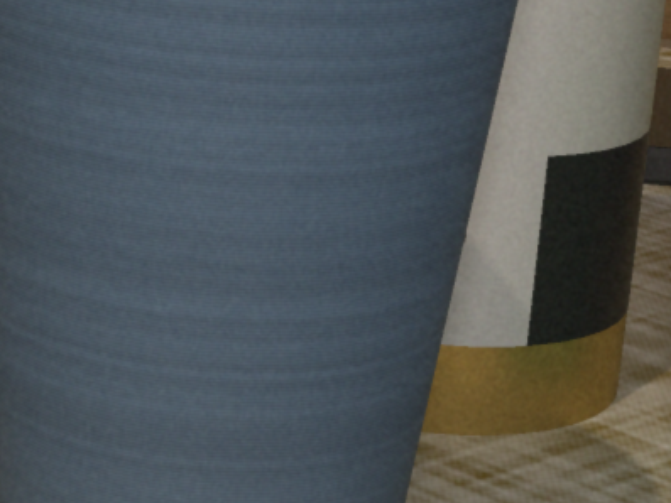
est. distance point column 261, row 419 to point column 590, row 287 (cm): 12.4
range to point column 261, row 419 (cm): 36.1
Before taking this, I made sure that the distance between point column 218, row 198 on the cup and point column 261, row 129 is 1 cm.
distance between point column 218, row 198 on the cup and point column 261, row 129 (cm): 1
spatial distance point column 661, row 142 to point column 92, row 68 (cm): 29.6
